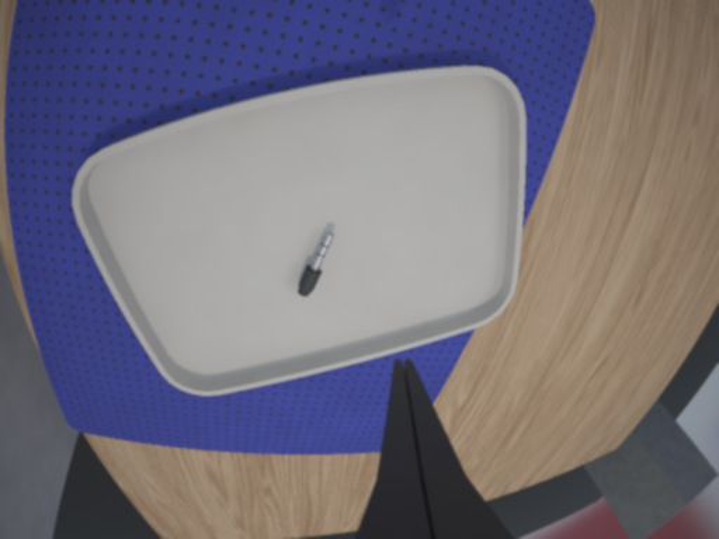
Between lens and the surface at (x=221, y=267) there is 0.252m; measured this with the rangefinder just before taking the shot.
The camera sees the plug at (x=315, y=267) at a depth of 0.258m.
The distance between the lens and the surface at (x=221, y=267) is 0.252m.
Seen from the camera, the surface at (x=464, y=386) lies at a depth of 0.394m.
